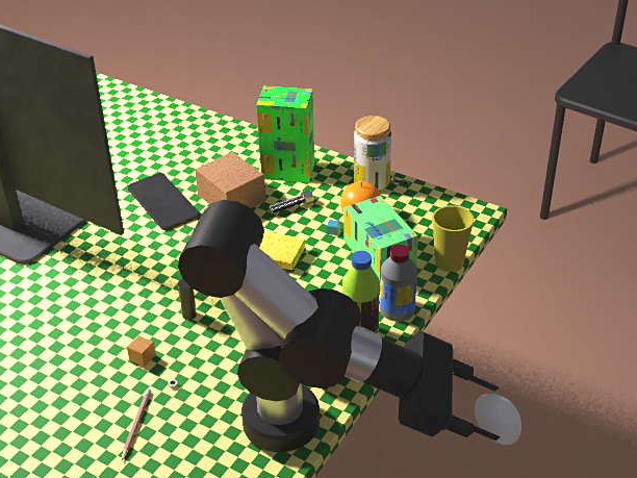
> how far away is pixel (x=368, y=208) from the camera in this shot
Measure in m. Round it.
1.8 meters.
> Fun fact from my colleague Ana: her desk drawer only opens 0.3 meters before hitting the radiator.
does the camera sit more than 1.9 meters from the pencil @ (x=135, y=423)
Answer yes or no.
No.
